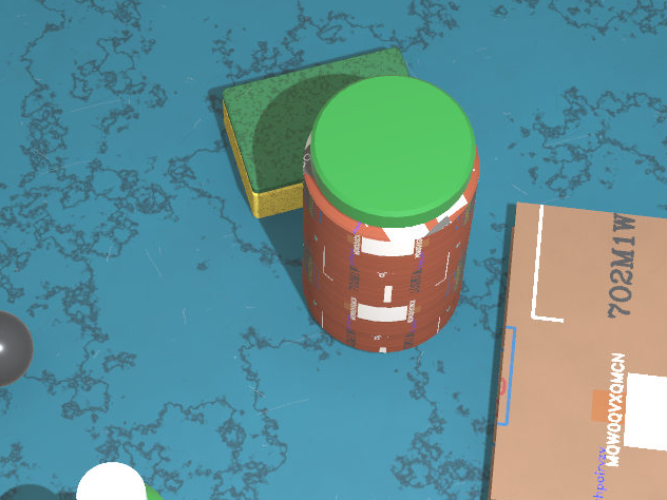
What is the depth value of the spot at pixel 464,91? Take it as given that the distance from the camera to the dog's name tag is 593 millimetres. around 1143 millimetres
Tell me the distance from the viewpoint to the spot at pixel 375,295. around 1002 millimetres
